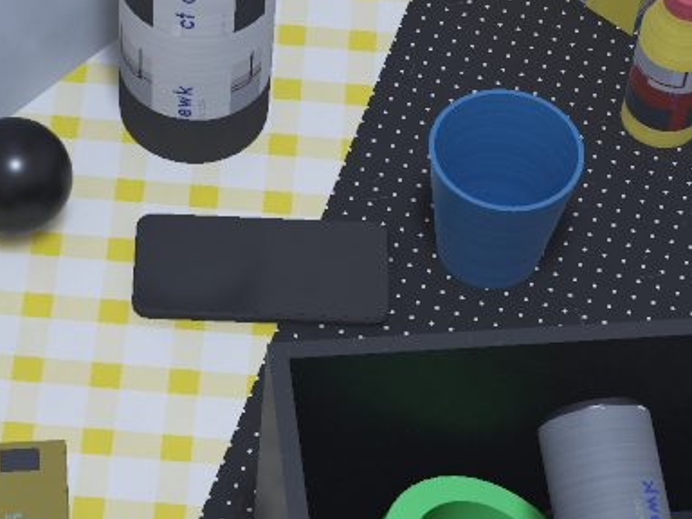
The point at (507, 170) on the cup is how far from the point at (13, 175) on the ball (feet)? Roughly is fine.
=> 1
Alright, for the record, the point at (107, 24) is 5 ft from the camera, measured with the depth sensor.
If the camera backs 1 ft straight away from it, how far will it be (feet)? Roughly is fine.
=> 6
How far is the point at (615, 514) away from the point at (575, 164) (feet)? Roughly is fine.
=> 1
